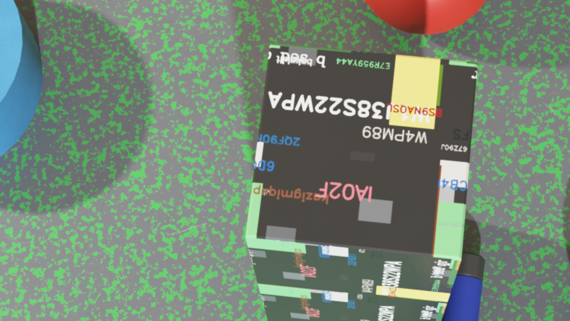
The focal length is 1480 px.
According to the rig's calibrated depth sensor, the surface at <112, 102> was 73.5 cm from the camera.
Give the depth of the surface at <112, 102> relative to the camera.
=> 73.5 cm.
